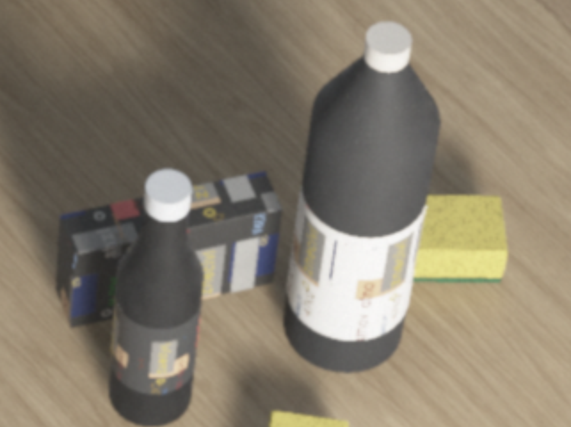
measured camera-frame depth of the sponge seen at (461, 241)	2.47 m
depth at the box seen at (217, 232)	2.41 m
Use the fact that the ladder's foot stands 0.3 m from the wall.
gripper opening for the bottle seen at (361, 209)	0.09 m
